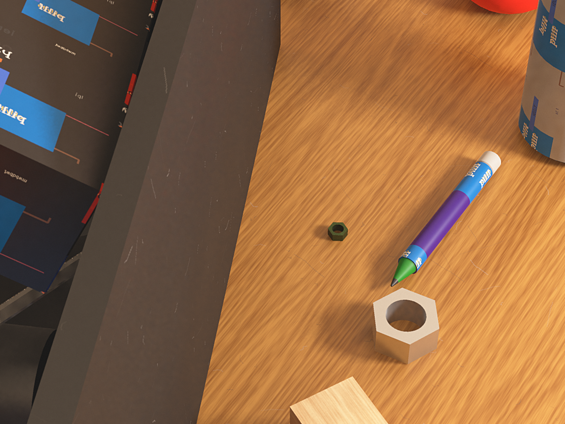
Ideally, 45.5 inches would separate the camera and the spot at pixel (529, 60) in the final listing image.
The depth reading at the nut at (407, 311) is 28.4 inches.
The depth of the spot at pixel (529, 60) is 30.8 inches.
